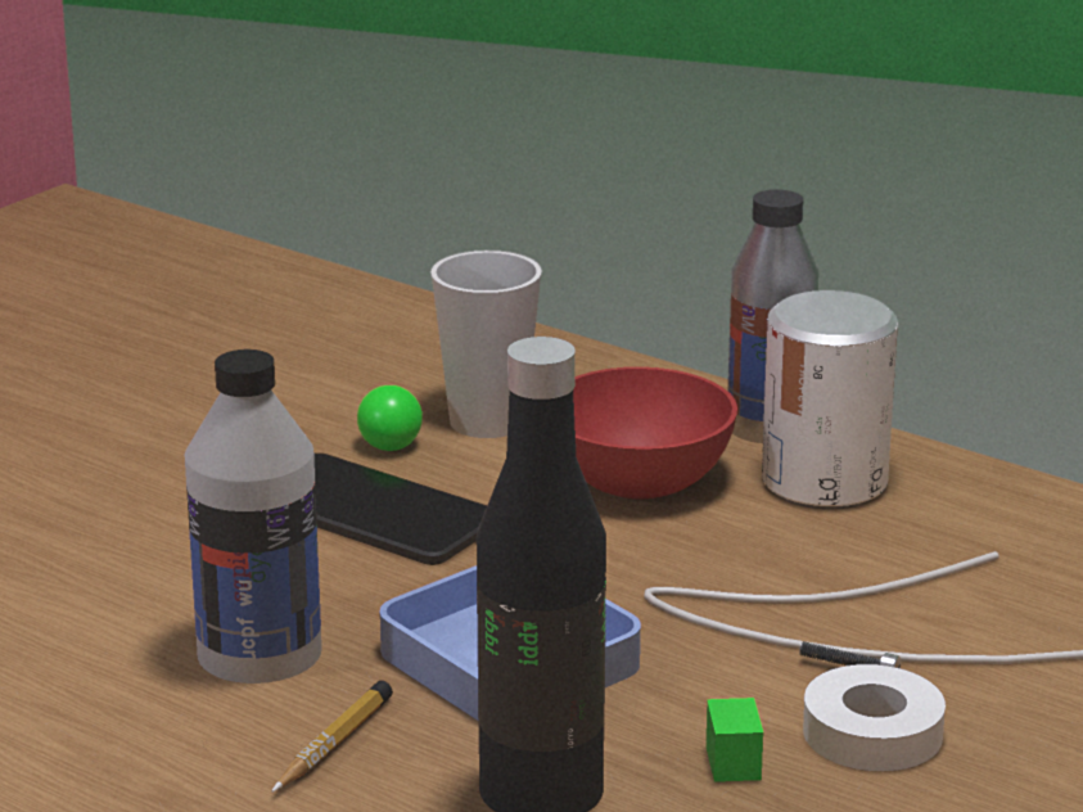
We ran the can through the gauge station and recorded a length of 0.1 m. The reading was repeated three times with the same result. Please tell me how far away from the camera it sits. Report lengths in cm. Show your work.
Actual size = 10.0 cm (as stated)
Endpoints: (825, 508), (833, 291)
Apparent size = sqrt((833 - 825)**2 + (508 - 291)**2) = 217 px
Focal length ~ 2650 px
Distance = focal length * actual size / apparent size = 2650 * 10.0 / 217 = 122.1 cm
